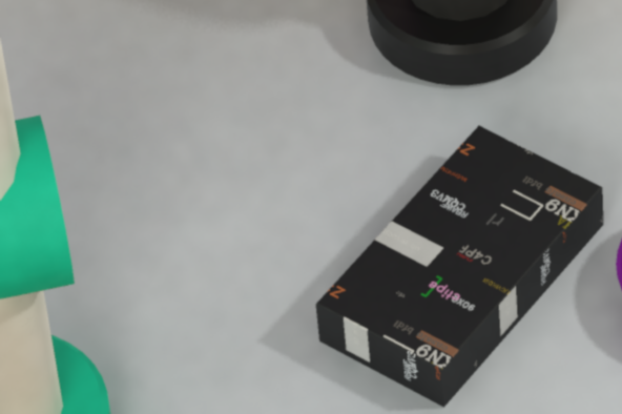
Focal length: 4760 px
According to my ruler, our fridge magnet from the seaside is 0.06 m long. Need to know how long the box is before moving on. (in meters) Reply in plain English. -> 0.16 m, roughly.
